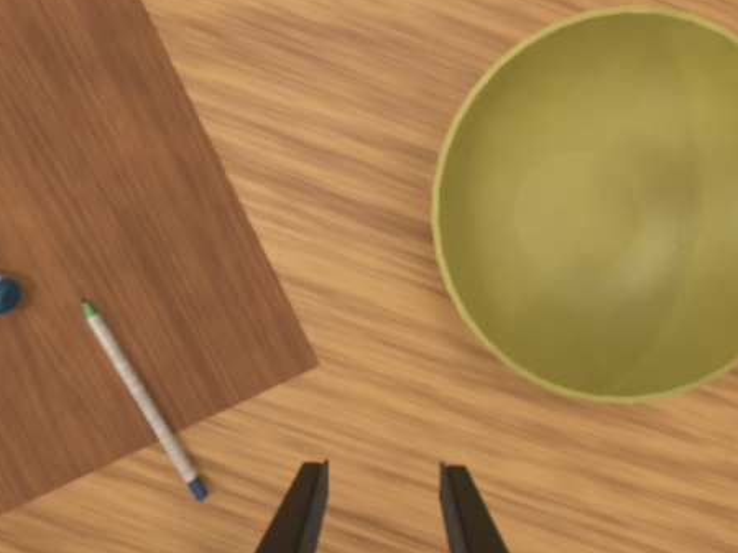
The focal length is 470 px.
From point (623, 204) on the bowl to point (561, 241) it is 41 millimeters.
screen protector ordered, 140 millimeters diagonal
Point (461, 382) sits 283 millimeters from the camera.
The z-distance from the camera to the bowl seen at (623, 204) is 267 millimeters.
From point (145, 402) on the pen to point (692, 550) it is 342 millimeters.
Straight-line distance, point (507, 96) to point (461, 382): 162 millimeters.
